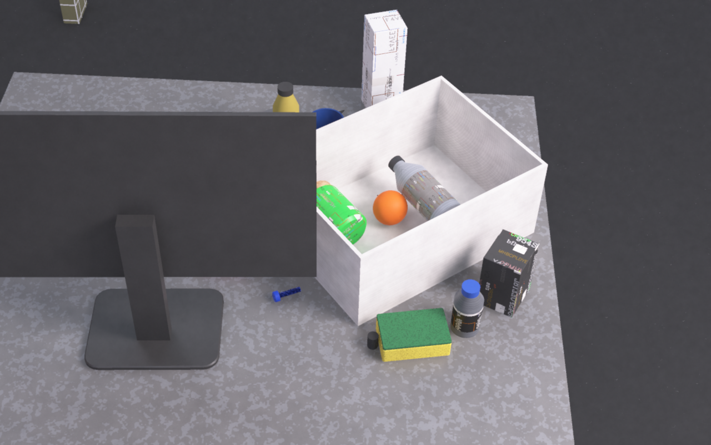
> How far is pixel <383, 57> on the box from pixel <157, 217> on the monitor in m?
roughly 0.68 m
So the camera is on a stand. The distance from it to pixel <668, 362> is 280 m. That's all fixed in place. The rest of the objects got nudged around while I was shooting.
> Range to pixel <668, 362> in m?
About 2.62 m, going by the photo. Is 280 m a typo?
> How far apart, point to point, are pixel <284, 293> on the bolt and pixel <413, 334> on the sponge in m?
It comes to 0.24 m.
